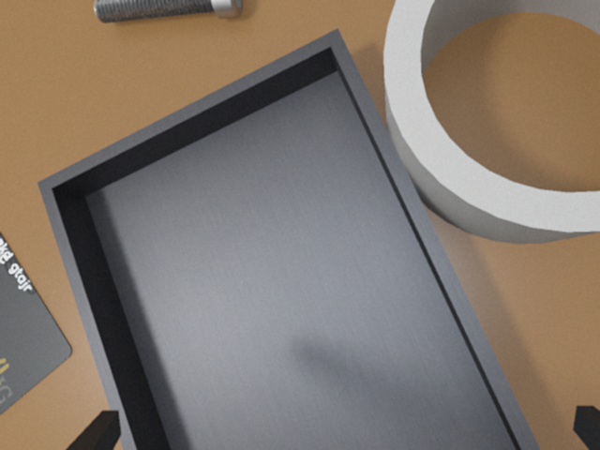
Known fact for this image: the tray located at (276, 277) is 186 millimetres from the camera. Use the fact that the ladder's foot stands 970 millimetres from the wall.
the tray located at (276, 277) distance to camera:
186 millimetres
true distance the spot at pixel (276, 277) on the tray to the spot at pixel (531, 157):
108 millimetres
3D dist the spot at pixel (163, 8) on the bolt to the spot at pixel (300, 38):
61 millimetres
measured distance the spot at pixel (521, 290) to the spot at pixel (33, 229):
212 millimetres
